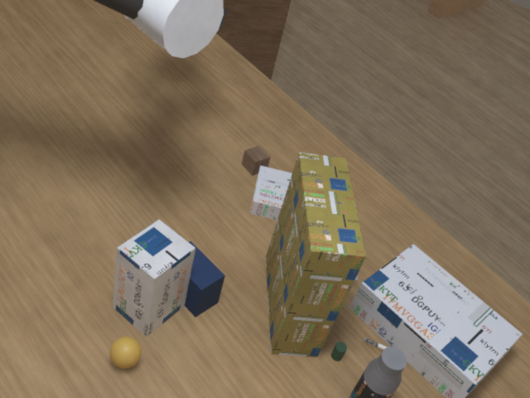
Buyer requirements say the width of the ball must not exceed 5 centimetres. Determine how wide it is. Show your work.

Distance ≈ 77.5 cm
Edges: (110, 352), (141, 352)
Apparent size = 141 - 110 = 31 px
Focal length ≈ 650 px
Actual size = distance × apparent size / focal length = 77.5 × 31 / 650 = 3.7 cm
